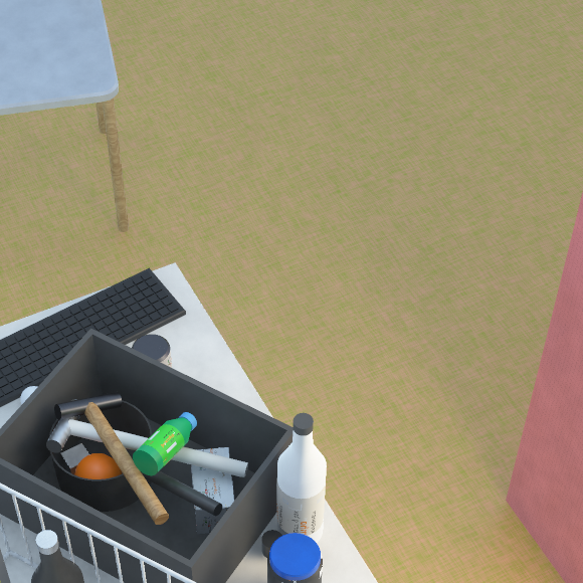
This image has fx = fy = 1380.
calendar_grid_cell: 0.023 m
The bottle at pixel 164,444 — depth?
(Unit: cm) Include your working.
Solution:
Physical size ≈ 4.6 cm
Edge pixels: (155, 432), (176, 453)
Apparent size = √((176 - 155)² + (453 - 432)²) = 30 px
Distance from the camera = focal length × physical size / apparent size = 1380 × 4.6 / 30 = 211.6 cm
